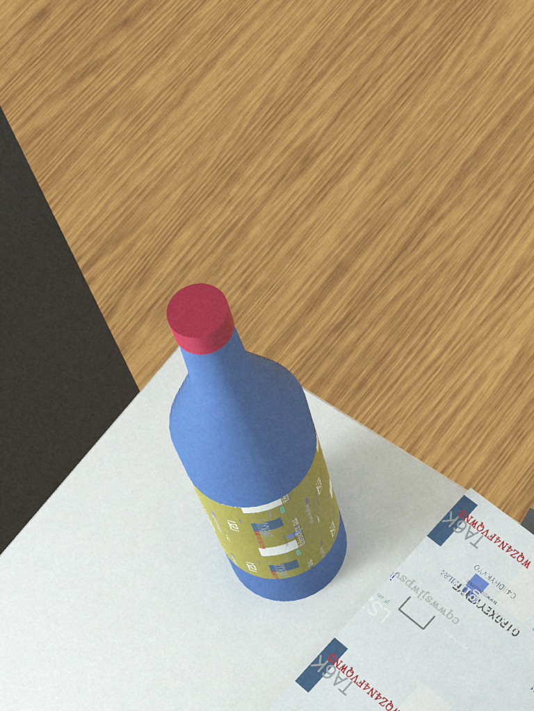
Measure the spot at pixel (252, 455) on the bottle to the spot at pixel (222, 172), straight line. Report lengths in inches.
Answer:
55.5 inches
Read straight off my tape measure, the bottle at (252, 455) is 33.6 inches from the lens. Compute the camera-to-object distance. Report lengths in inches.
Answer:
33.6 inches
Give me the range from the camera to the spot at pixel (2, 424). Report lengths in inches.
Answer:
50.6 inches
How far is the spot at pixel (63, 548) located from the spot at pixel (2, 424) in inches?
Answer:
9.5 inches
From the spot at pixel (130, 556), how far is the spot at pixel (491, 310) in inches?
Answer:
42.9 inches
